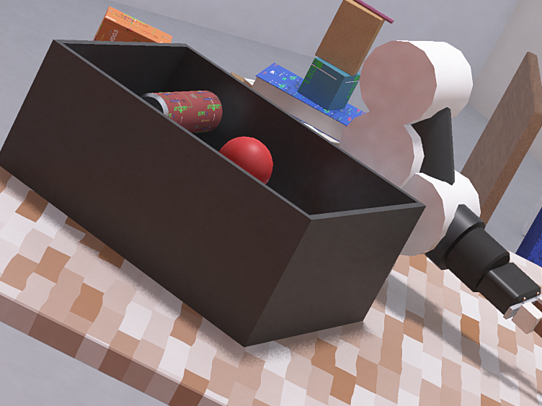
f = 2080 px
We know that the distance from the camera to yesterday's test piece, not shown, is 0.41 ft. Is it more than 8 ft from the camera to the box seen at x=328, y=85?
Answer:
Yes.
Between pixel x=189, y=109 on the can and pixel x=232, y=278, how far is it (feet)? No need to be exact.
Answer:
Around 1 ft.
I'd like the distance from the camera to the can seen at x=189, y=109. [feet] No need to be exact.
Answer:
Around 8 ft.
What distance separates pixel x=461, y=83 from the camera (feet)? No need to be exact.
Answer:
Around 9 ft.
